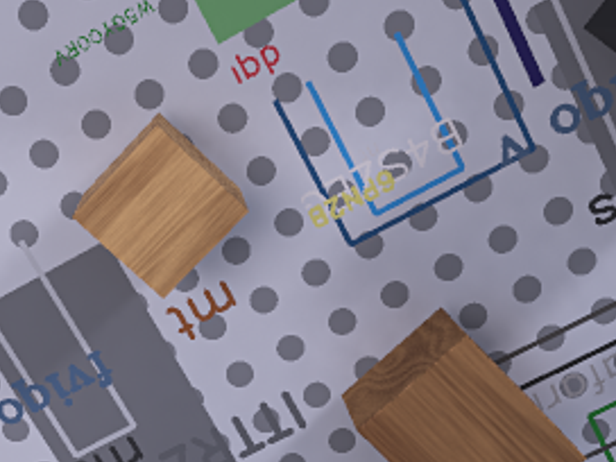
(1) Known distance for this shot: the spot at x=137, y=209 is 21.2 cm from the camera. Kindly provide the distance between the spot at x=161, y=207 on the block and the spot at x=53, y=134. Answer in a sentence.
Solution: I get 4.3 cm.
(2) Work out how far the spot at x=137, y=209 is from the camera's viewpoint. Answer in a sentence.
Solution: The depth is 21.2 cm.
